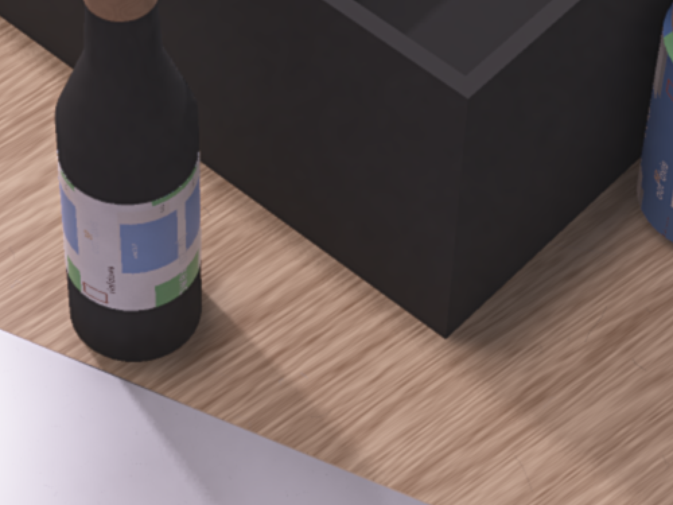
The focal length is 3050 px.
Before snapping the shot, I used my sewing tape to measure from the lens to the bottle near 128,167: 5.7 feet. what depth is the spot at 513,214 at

Approximately 6.2 feet.

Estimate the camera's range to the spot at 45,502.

Approximately 5.9 feet.

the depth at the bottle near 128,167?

5.7 feet.

